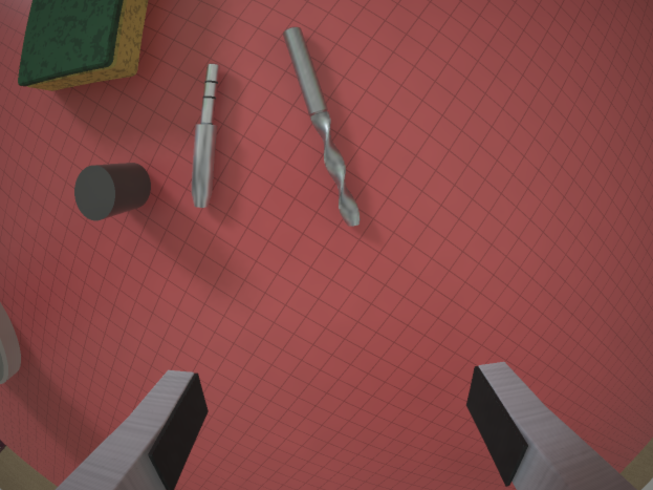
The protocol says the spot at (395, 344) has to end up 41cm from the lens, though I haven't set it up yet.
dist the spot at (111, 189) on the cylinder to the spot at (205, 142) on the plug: 4.7cm
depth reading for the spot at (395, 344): 17.9cm
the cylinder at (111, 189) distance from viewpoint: 12.4cm
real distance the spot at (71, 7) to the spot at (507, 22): 22.3cm
